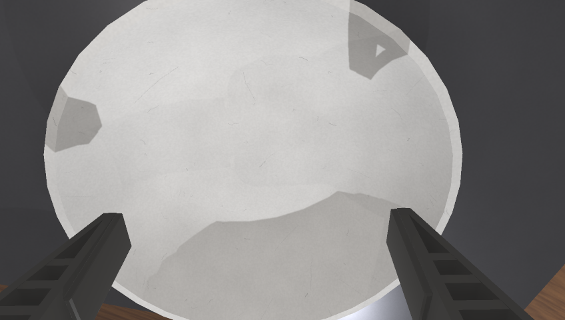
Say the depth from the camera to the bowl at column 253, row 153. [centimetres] Seen from the camera, the bowl at column 253, row 153 lies at a depth of 15 centimetres.
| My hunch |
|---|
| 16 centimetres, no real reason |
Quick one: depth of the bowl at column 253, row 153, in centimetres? Seen from the camera, the bowl at column 253, row 153 lies at a depth of 15 centimetres.
